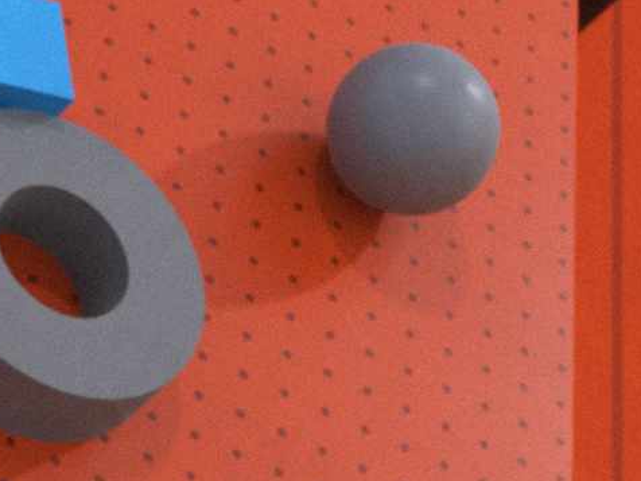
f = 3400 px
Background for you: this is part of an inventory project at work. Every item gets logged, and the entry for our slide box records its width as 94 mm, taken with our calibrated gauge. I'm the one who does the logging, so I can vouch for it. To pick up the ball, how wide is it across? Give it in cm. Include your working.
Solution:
Distance ≈ 76.9 cm
Endpoints: (326, 128), (500, 128)
Size in the image = 500 - 326 = 174 px
Real size = distance × size in the image / focal length = 76.9 × 174 / 3400 = 3.9 cm
